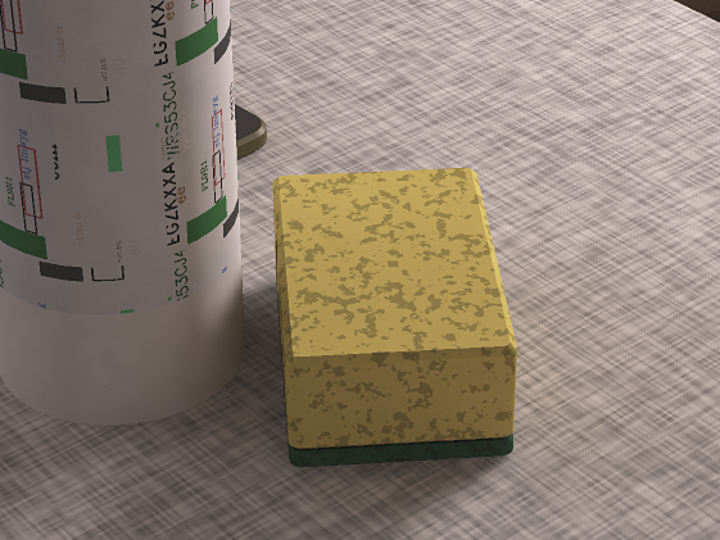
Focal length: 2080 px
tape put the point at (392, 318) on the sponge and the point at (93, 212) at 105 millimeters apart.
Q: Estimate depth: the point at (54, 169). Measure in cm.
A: 66.5 centimetres
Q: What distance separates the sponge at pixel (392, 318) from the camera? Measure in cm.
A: 69.5 centimetres
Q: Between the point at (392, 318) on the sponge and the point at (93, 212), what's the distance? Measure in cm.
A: 10.5 centimetres
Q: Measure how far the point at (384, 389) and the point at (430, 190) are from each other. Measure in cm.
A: 10.4 centimetres
